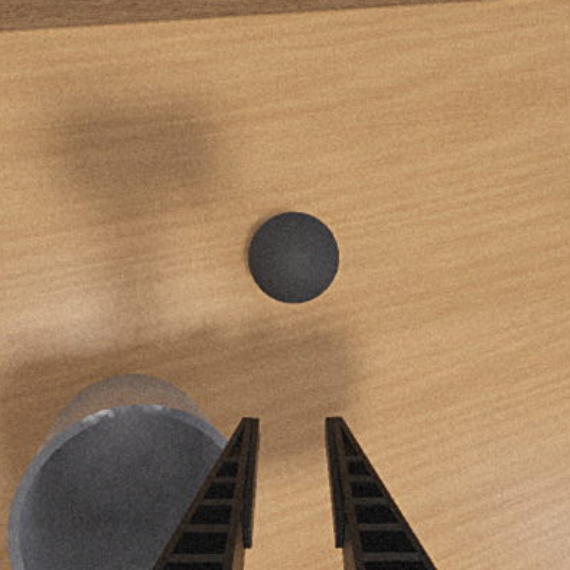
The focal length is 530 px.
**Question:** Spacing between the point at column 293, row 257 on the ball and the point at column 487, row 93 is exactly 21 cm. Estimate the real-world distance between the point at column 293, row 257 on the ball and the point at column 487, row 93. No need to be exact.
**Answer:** 21 cm

